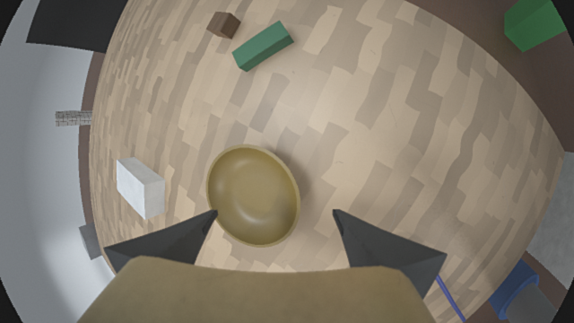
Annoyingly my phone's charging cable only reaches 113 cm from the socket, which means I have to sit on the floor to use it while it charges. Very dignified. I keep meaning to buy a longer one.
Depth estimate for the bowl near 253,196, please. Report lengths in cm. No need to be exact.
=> 19 cm
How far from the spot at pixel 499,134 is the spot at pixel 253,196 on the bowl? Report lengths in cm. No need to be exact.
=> 26 cm
